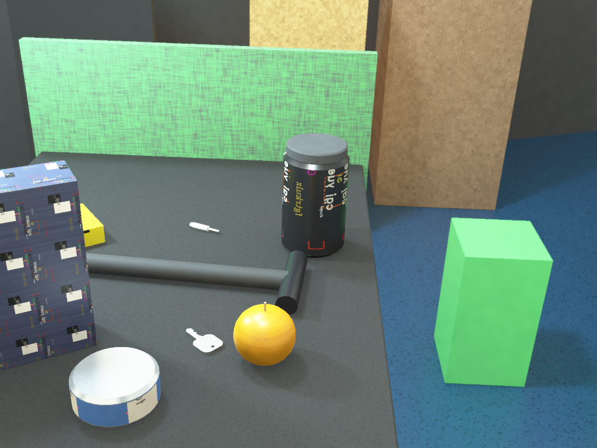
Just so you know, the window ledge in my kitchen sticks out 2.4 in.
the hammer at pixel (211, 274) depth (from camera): 34 in
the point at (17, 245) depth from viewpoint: 27 in
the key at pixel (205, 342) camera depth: 30 in
